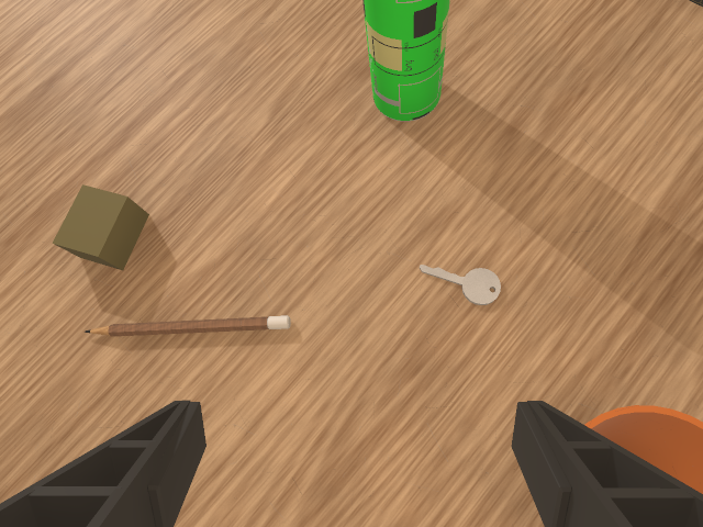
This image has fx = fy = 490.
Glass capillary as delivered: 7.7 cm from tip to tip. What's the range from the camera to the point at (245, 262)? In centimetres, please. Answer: 35.6 cm.
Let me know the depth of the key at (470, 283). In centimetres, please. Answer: 32.8 cm.
